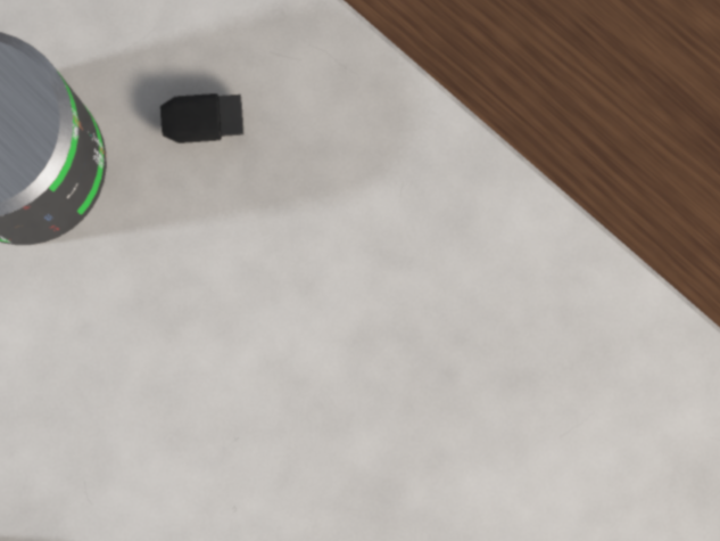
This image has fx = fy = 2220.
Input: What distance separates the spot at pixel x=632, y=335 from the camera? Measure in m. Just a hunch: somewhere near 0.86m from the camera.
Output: 0.88m.
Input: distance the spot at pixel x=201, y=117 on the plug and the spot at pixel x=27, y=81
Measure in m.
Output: 0.12m.
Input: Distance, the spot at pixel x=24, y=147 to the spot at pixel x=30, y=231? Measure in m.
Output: 0.07m.
